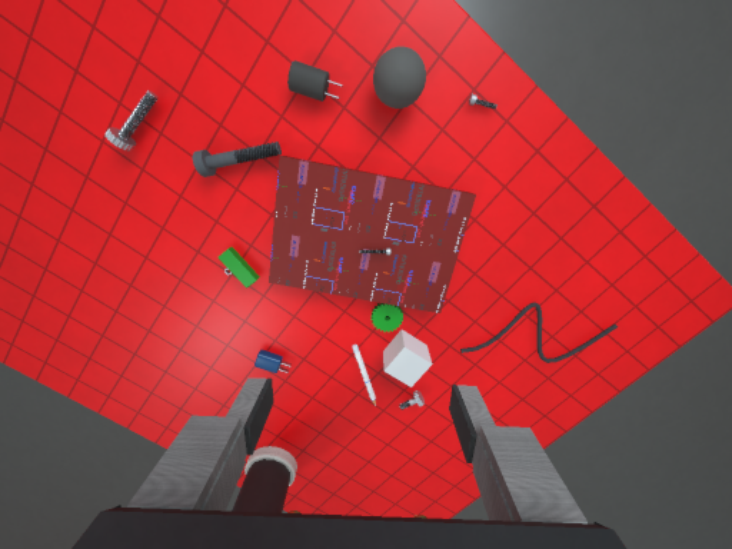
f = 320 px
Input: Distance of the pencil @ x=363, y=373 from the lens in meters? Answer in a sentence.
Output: In camera coordinates, the pencil @ x=363, y=373 has a depth of 0.496 metres.
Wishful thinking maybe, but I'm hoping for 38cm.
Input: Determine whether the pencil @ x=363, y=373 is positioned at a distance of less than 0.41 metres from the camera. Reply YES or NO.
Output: NO
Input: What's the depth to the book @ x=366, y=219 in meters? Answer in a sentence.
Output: The camera sees the book @ x=366, y=219 at a depth of 0.396 metres.
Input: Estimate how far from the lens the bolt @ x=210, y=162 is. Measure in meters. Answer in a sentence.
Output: The camera is separated from the bolt @ x=210, y=162 by 0.379 metres.
